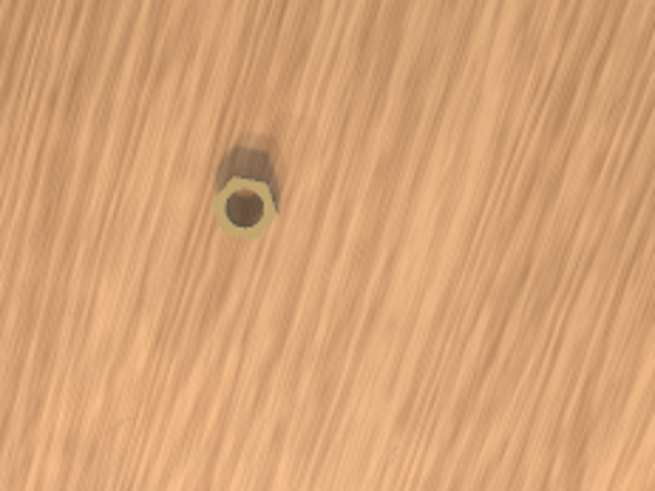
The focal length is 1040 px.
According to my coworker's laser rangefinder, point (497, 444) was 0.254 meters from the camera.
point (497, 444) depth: 0.254 meters
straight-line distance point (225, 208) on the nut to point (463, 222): 0.055 meters
